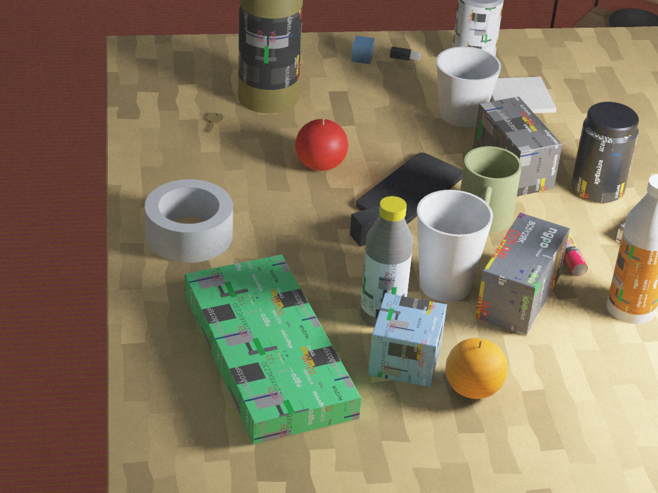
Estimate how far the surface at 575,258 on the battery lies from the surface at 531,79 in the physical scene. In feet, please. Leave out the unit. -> 1.5
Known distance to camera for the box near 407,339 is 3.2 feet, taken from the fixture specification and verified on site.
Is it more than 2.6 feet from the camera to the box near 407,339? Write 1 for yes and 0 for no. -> 1
